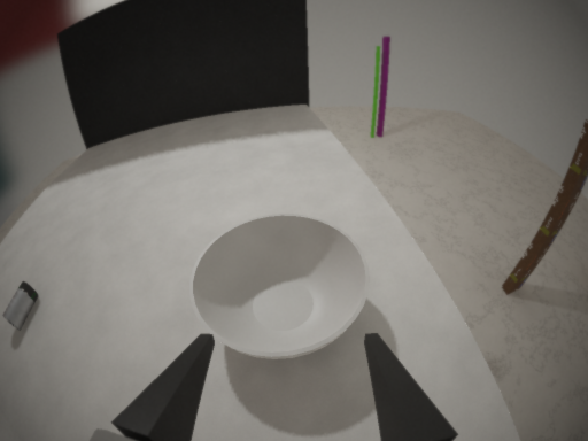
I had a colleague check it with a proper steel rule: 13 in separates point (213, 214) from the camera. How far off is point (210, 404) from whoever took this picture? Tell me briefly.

Depth: 5.8 in.

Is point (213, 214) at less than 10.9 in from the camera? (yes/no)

no

